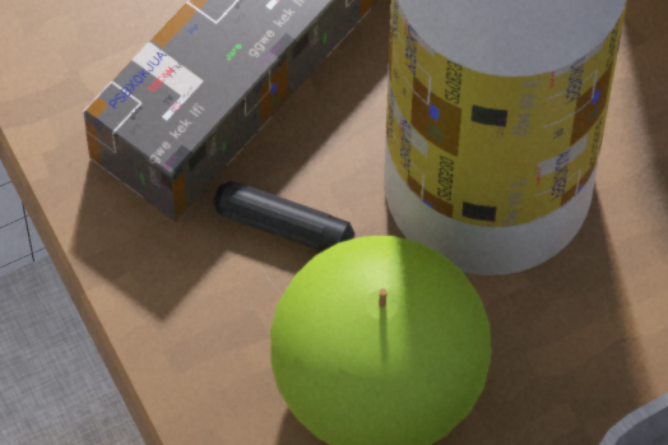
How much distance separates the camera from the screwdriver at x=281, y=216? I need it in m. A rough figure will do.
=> 1.14 m
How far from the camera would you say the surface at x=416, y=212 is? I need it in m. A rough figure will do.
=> 1.13 m
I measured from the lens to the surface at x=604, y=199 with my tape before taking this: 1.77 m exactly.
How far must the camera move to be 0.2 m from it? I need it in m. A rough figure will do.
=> 1.57 m
